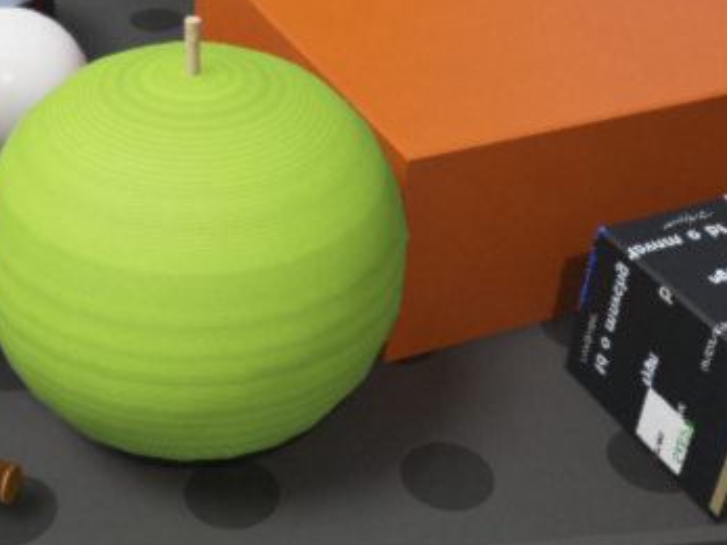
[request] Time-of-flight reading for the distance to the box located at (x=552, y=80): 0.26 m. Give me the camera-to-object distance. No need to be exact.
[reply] 0.26 m
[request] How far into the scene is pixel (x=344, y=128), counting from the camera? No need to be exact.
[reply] roughly 0.21 m
